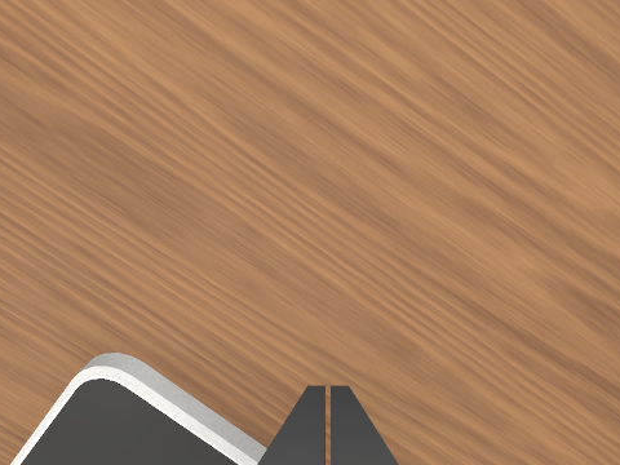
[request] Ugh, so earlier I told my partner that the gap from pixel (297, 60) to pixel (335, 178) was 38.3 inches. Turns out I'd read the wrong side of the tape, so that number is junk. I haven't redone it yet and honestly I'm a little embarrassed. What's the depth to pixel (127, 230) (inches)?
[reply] Approximately 4.2 inches.
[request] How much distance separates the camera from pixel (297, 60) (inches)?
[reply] Approximately 3.6 inches.
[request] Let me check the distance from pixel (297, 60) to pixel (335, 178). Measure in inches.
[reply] They're about 0.9 inches apart.
